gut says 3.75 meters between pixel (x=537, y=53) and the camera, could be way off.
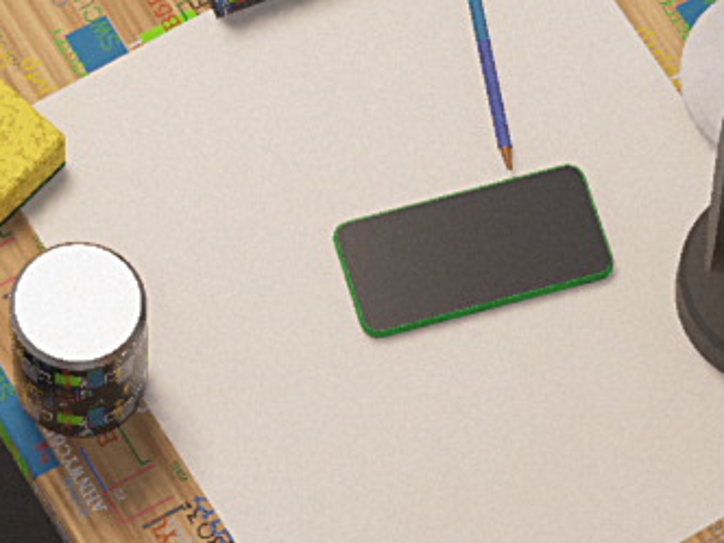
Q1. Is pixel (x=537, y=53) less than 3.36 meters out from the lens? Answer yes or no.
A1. Yes.

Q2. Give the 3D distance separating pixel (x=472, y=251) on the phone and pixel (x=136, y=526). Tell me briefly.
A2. A straight line from pixel (x=472, y=251) on the phone to pixel (x=136, y=526) would be 0.25 meters long.

